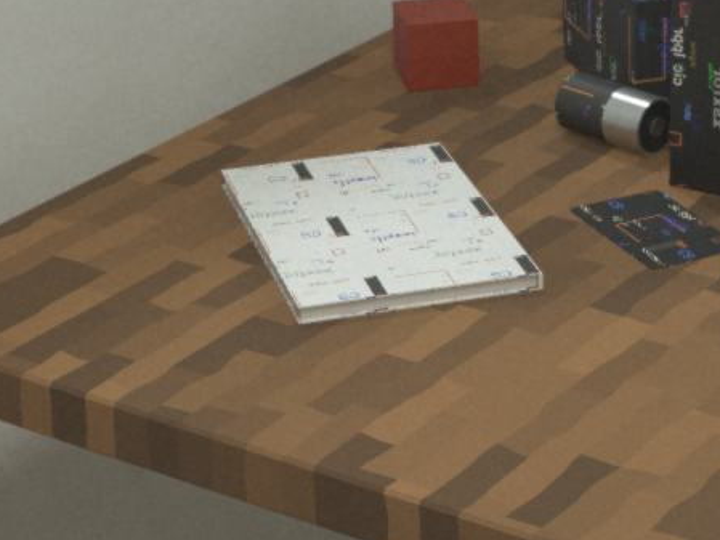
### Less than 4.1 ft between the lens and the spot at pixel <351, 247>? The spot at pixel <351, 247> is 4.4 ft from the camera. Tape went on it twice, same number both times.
No

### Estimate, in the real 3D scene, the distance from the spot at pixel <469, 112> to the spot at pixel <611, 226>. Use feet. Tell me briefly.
Straight line: 0.6 ft.

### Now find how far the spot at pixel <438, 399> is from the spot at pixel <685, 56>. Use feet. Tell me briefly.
0.9 ft

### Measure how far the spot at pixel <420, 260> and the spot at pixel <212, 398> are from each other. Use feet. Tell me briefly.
Straight line: 0.5 ft.

